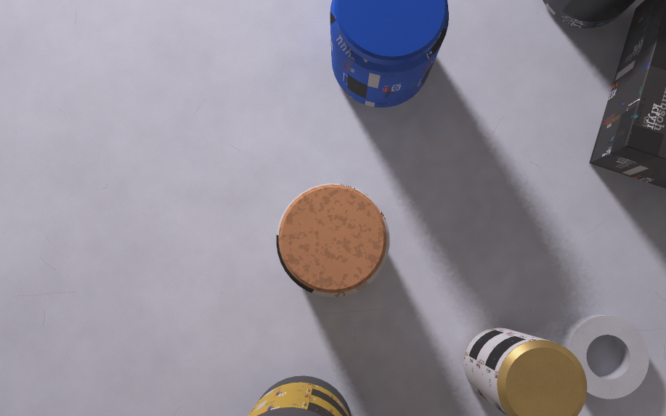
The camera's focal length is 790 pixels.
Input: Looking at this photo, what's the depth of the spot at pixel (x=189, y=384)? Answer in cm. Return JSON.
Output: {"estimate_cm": 59.6}
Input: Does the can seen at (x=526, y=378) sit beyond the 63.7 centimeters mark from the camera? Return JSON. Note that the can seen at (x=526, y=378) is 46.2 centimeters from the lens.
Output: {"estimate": false}
